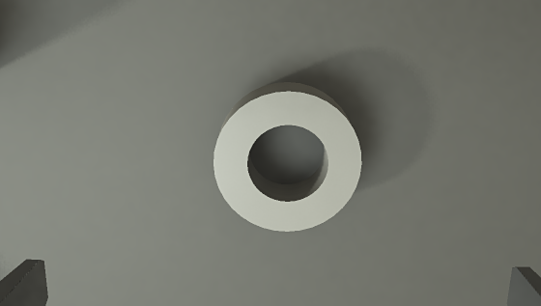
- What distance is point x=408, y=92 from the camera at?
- 22.7cm
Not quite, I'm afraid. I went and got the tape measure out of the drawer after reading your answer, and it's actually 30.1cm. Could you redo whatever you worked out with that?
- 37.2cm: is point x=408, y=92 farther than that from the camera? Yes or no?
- No
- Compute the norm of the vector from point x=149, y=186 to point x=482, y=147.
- 19.3cm
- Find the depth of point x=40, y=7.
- 28.9cm
